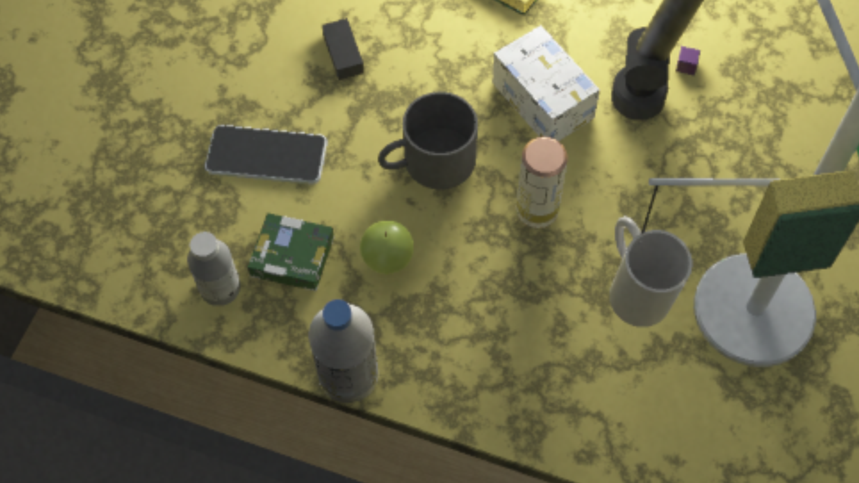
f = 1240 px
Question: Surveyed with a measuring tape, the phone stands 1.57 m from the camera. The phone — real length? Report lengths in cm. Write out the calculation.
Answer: Distance from the camera = 157.0 cm, as given
Edge pixels: (209, 148), (324, 160)
Apparent span = √((324 − 209)² + (160 − 148)²) = 116 px
True span = distance from the camera × apparent span / focal length = 157.0 × 116 / 1240 = 14.7 cm
